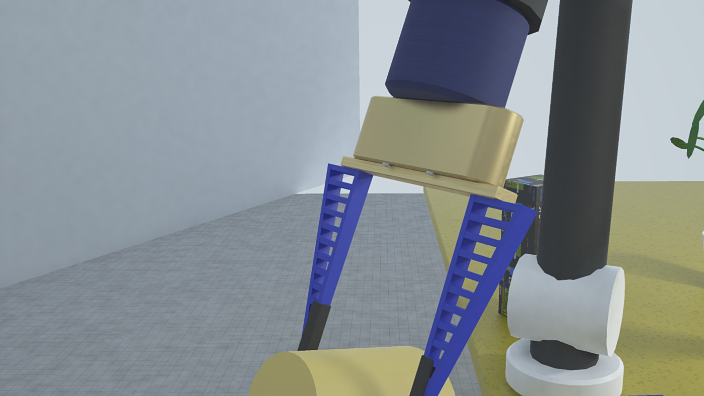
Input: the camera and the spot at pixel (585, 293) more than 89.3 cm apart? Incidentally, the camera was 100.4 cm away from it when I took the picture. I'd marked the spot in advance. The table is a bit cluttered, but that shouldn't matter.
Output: Yes
